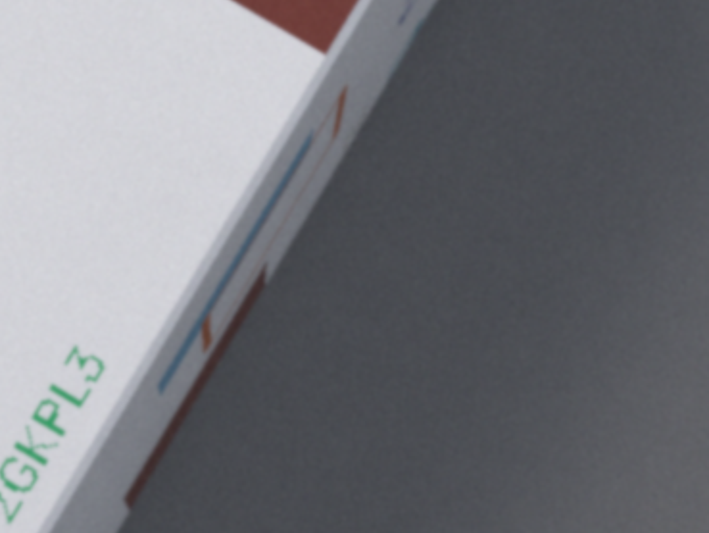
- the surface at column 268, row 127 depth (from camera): 25.4 cm
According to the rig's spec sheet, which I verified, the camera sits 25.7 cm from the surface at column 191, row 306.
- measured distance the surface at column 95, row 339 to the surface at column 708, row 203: 10.7 cm
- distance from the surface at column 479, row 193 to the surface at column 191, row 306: 8.5 cm
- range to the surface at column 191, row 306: 25.7 cm
